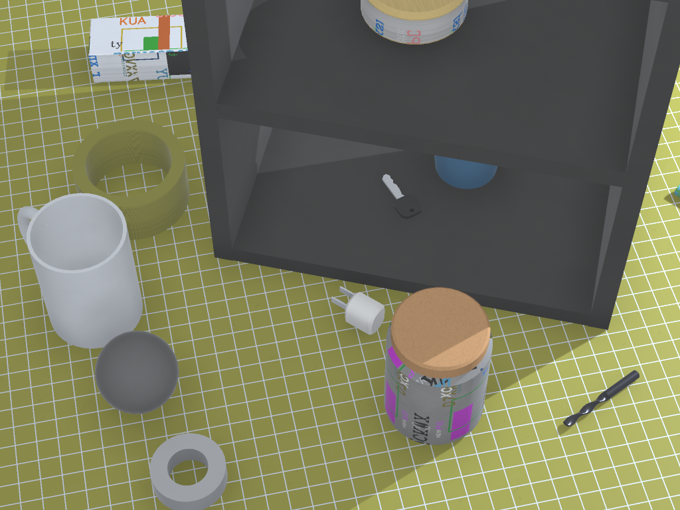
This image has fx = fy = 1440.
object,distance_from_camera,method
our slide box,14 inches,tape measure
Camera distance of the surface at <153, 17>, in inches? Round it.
around 54 inches
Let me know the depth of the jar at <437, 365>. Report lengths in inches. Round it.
around 42 inches
